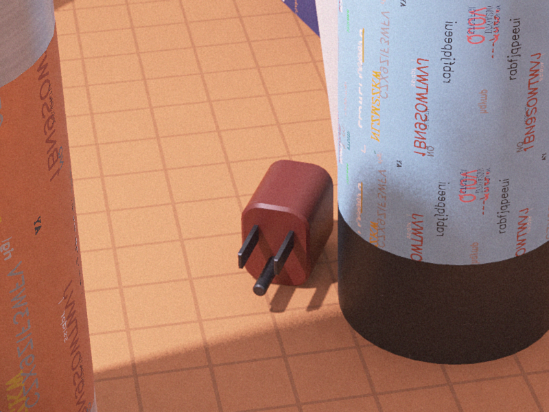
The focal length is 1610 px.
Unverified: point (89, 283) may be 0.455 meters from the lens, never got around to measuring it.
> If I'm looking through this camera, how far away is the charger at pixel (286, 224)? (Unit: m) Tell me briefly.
Along the camera's viewing axis, the charger at pixel (286, 224) is 0.547 meters out.
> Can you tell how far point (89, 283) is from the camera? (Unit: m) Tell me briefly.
Along the camera's viewing axis, point (89, 283) is 0.566 meters out.
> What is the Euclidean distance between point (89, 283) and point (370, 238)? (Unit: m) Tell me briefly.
A straight line from point (89, 283) to point (370, 238) would be 0.111 meters long.
